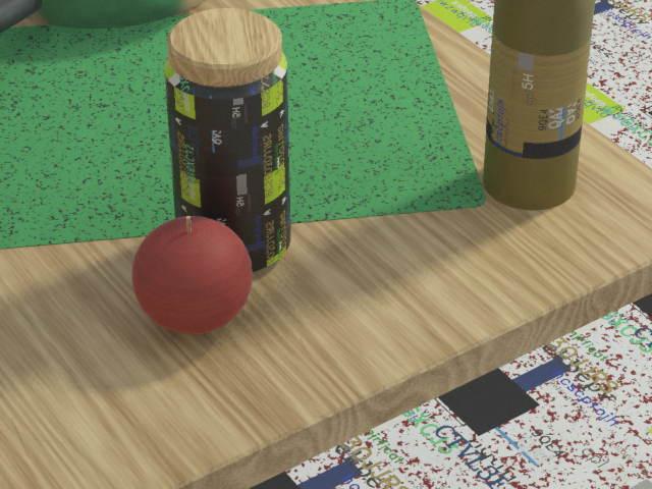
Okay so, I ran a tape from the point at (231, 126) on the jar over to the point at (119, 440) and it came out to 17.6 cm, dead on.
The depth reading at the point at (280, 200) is 97.4 cm.
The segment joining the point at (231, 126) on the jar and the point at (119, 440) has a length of 17.6 cm.
